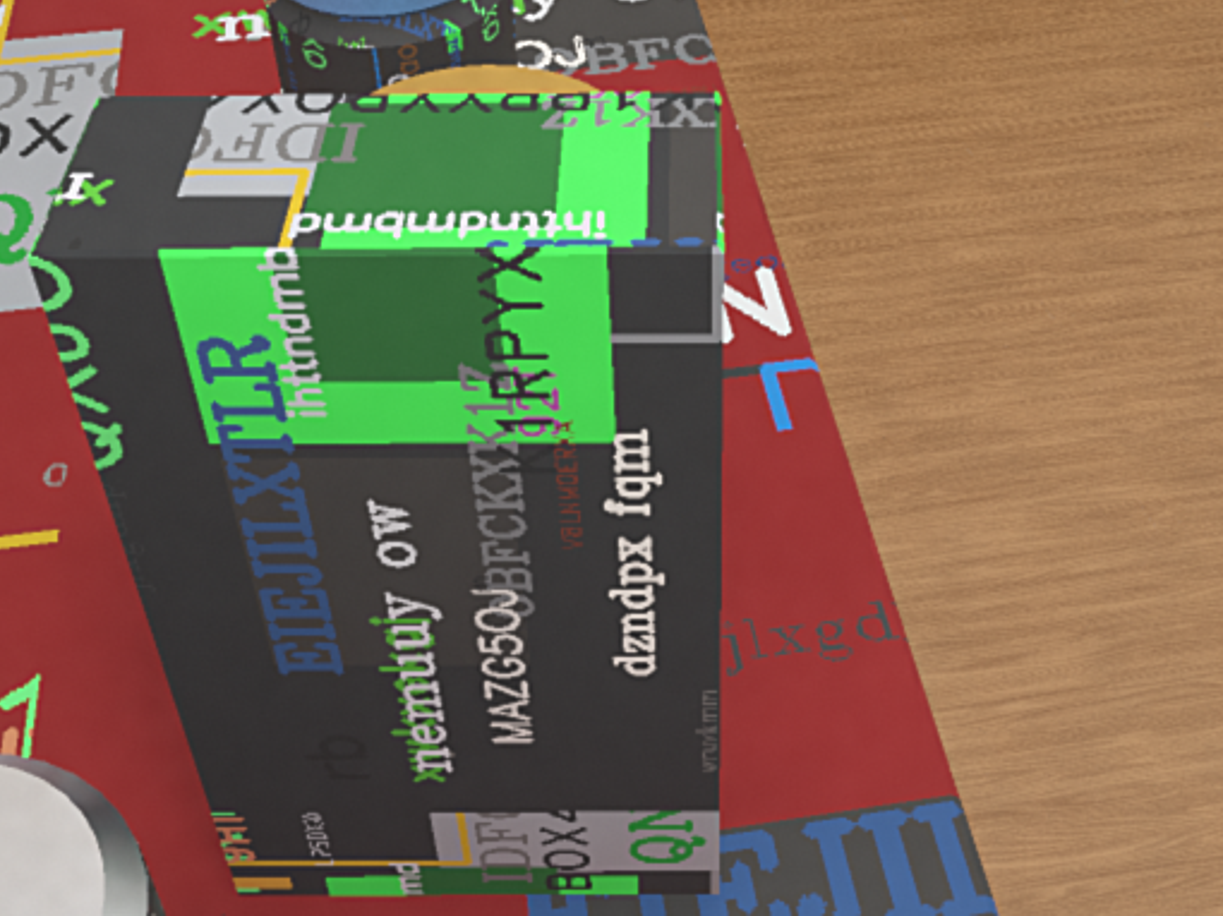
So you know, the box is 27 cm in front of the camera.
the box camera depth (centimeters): 27
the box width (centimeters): 9
